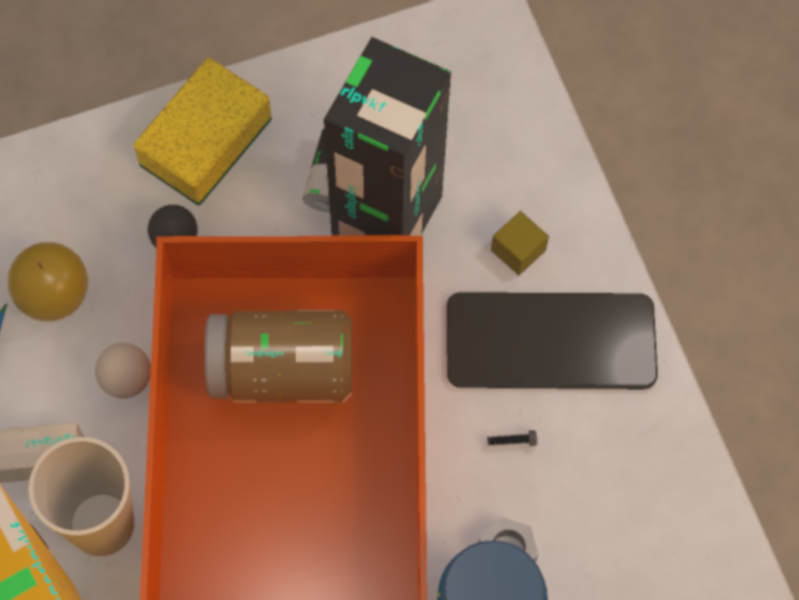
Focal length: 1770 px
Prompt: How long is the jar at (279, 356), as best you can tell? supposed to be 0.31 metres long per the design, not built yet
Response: Looks like 0.11 metres.

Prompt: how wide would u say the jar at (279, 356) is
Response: My estimate is 0.07 metres.

